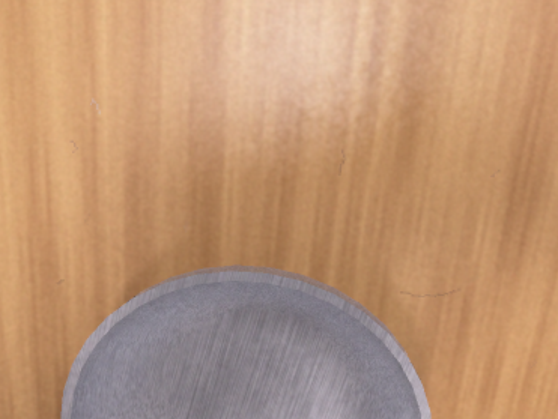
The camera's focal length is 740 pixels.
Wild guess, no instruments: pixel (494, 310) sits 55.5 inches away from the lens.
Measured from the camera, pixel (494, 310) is 9.6 inches away.
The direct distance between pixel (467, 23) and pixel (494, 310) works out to 3.7 inches.
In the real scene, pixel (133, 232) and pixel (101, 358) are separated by 1.7 inches, point to point.
